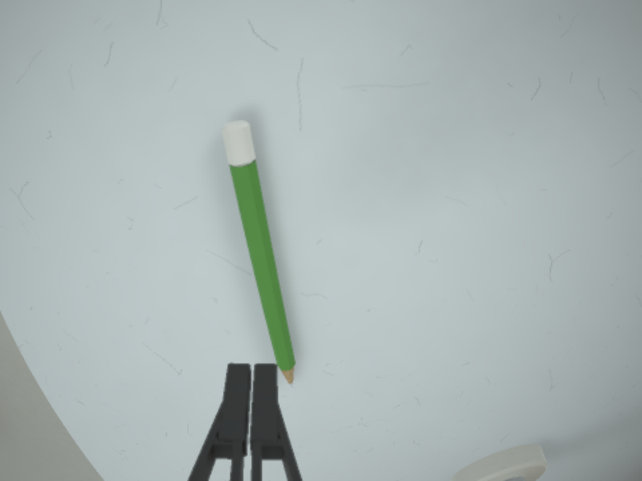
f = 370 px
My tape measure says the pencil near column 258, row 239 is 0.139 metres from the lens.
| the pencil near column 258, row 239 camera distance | 0.139 metres. |
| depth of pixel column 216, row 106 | 0.12 metres. |
